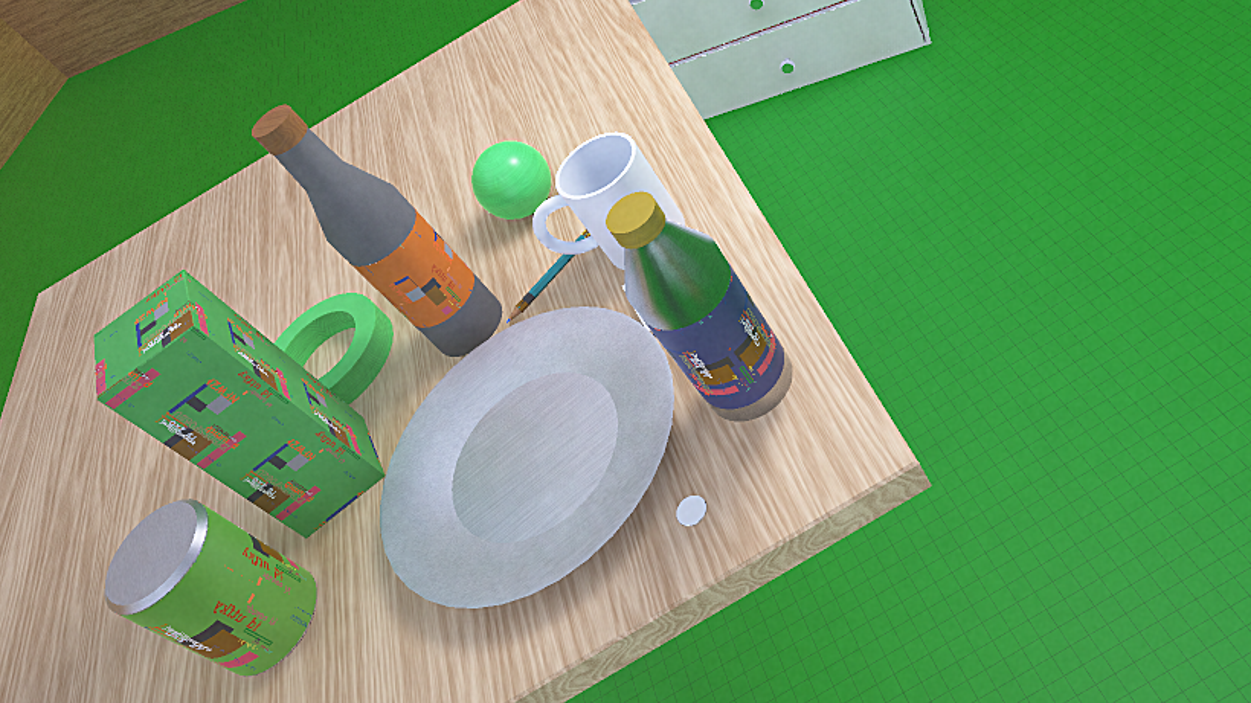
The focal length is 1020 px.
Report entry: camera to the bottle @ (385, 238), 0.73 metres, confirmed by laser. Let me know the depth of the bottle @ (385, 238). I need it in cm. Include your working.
Depth = 73.0 cm (from the question)
No estimate is needed, so the answer is 73.0 cm.
